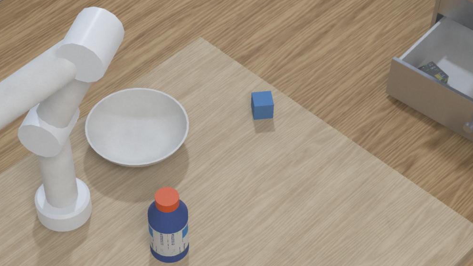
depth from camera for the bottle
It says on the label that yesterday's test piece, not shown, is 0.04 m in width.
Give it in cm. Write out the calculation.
Actual size ≈ 4.9 cm
Edges: (149, 225), (188, 224)
Apparent size = √((188 - 149)² + (225 - 224)²) = 39 px
Focal length ≈ 1020 px
Distance from the camera = focal length · actual size / apparent size = 1020 · 4.9 / 39 = 128.2 cm
